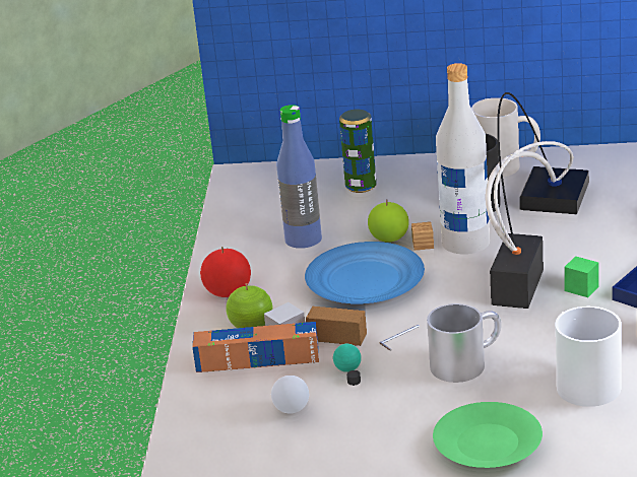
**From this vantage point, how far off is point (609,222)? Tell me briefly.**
About 2.65 m.

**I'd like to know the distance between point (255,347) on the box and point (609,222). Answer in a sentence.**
It's about 0.65 m.

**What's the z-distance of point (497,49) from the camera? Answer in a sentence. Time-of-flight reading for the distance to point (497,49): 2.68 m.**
It's 2.68 m away.

